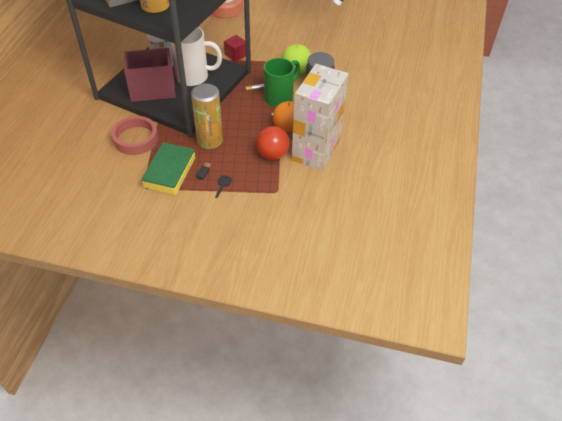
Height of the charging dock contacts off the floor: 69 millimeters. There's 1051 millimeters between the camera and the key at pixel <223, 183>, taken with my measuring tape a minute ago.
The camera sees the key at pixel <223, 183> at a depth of 1051 millimeters.
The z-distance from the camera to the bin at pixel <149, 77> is 1133 millimeters.
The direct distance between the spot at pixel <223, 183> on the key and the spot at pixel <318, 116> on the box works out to 206 millimeters.
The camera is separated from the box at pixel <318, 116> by 987 millimeters.
